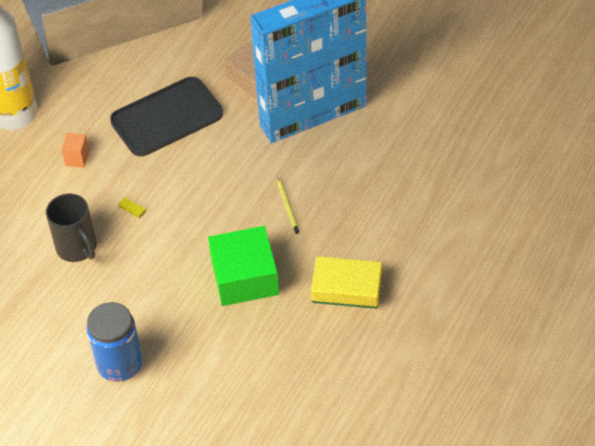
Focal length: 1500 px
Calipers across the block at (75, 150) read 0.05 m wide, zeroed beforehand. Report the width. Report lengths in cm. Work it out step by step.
Physical size = 5.0 cm (your figure)
No estimate is needed, so the answer is 5.0 cm.
